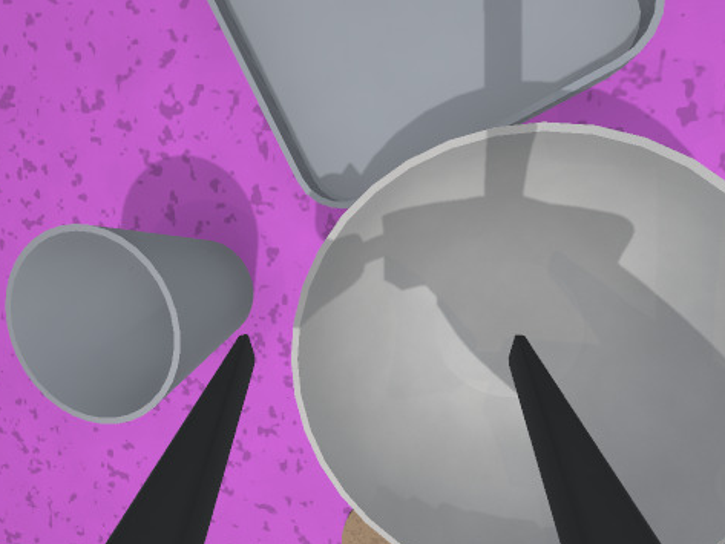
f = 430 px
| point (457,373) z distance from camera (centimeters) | 24 |
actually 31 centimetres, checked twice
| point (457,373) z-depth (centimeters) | 31 |
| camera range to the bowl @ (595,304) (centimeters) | 28 |
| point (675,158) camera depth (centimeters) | 18 |
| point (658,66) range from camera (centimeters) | 26 |
